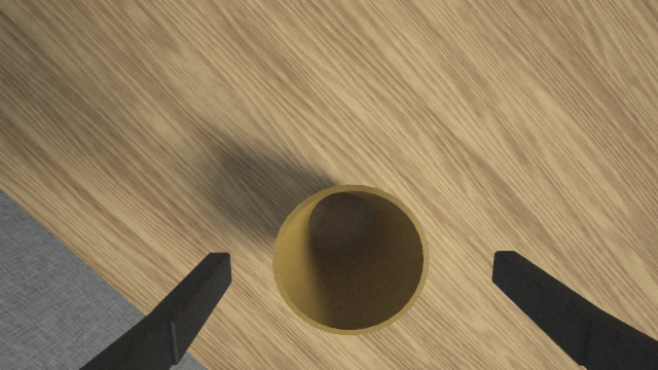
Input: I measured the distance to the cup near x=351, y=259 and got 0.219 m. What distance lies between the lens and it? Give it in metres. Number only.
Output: 0.219
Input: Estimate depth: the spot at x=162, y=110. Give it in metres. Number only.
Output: 0.211
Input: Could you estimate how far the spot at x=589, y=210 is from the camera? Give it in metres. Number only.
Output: 0.227
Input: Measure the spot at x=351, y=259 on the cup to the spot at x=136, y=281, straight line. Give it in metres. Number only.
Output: 0.161
